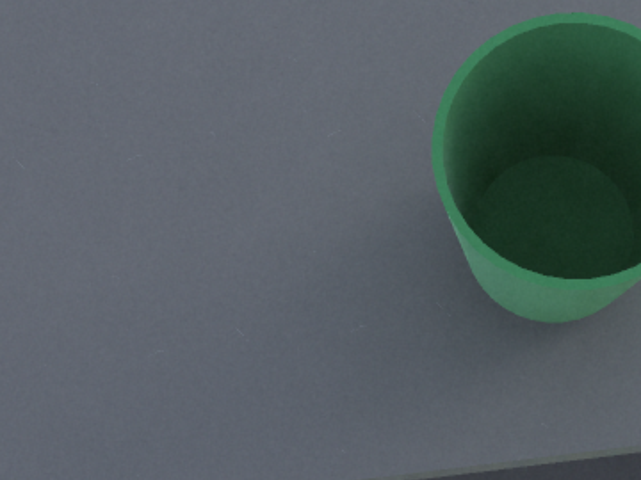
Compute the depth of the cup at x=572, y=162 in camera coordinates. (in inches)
roughly 36 in

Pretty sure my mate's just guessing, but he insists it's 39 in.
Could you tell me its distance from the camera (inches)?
roughly 36 in

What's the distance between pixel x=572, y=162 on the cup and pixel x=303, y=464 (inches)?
roughly 5 in

